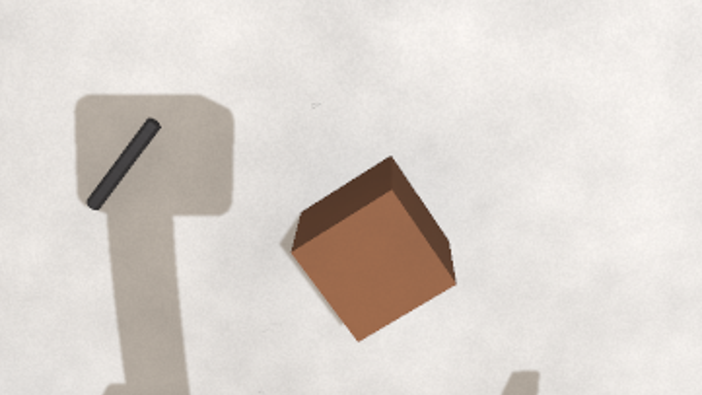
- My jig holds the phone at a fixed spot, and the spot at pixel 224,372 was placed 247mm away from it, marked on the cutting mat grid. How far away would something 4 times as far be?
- 988mm
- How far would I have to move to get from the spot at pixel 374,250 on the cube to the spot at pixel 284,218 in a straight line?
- roughly 35mm
